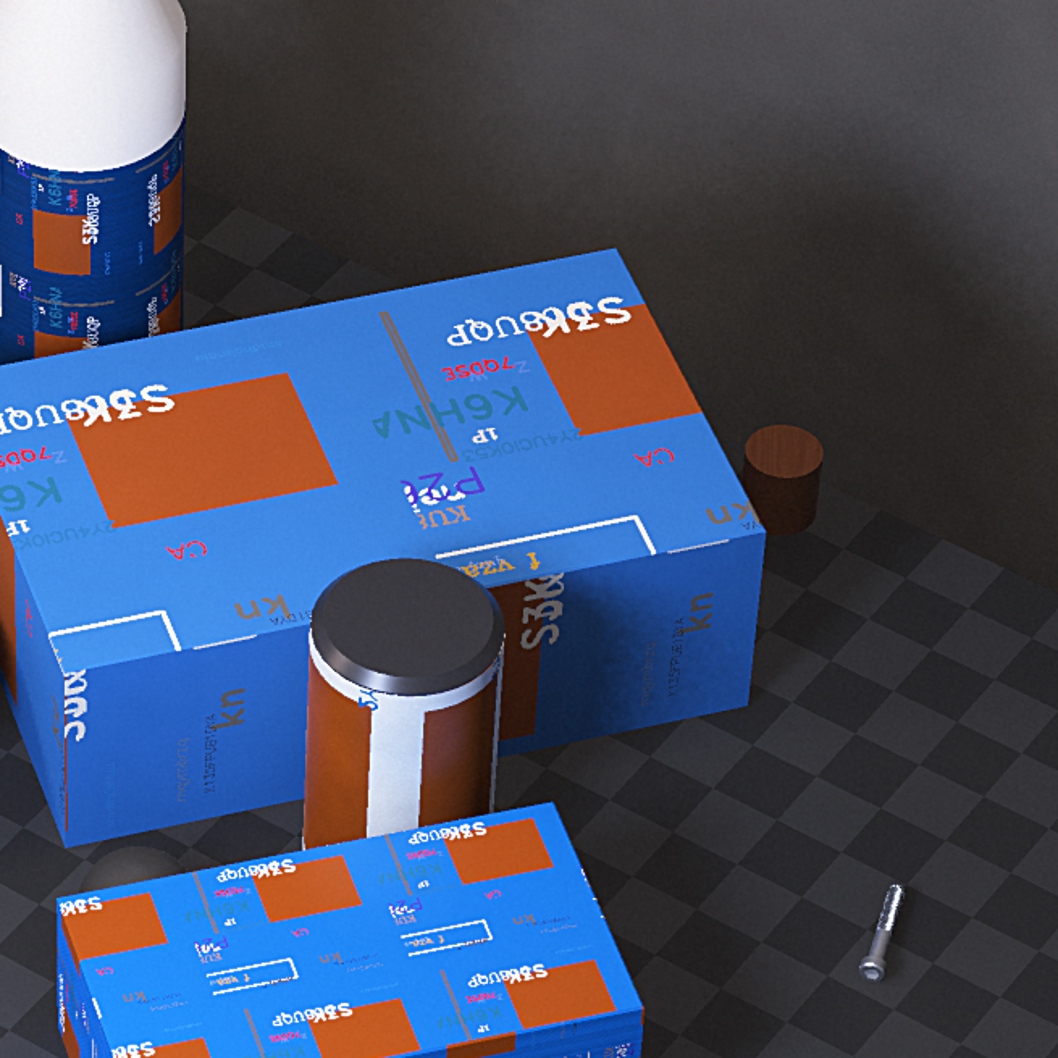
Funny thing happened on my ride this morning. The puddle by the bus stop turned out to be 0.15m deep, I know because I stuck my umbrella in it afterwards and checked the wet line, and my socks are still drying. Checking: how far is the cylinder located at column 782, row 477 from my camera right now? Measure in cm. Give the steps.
Actual size ≈ 2.7 cm
Opposite edges: (743, 476), (817, 484)
Size in pixels = √((817 - 743)² + (484 - 476)²) = 74 px
Focal length ≈ 6110 px
Distance = focal length · actual size / size in pixels = 6110 · 2.7 / 74 = 222.9 cm
